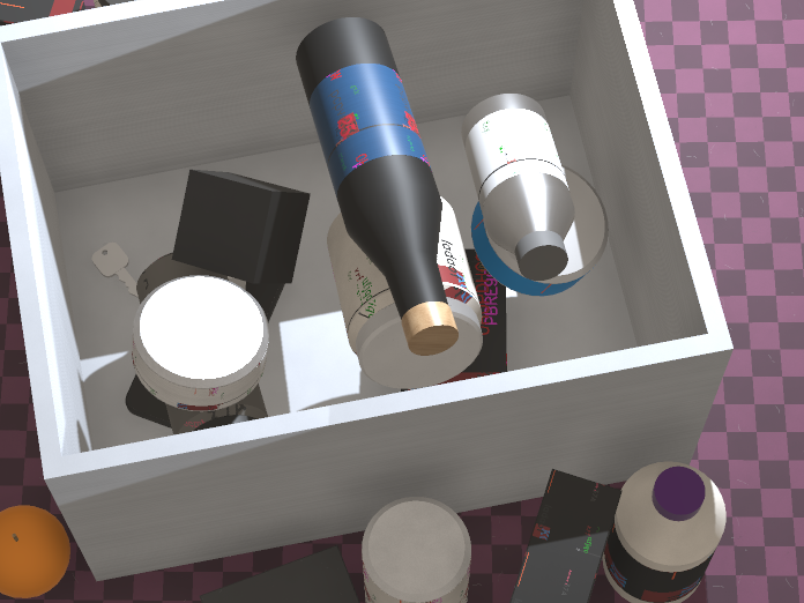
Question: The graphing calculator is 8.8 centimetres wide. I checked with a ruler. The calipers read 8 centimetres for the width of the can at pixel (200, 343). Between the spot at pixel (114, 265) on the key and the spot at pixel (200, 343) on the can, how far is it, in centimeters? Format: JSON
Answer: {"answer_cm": 19}

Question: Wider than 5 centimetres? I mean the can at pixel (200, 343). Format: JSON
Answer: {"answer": true}

